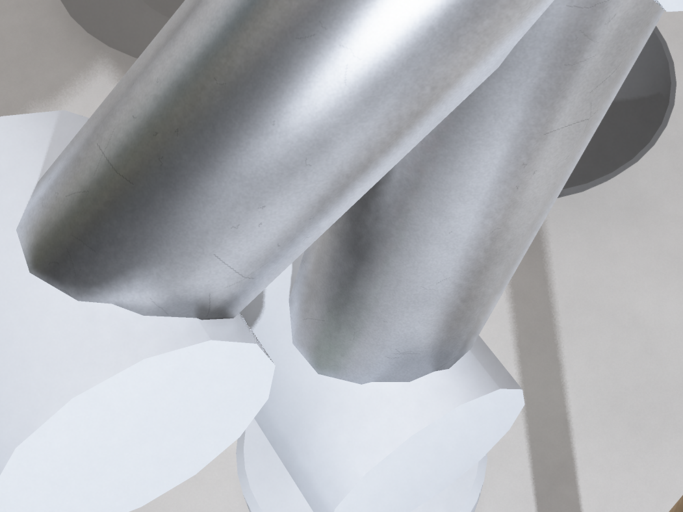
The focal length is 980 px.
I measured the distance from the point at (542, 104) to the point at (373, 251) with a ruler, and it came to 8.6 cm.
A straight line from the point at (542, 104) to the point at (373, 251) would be 8.6 cm long.
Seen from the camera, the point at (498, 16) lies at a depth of 24.8 cm.
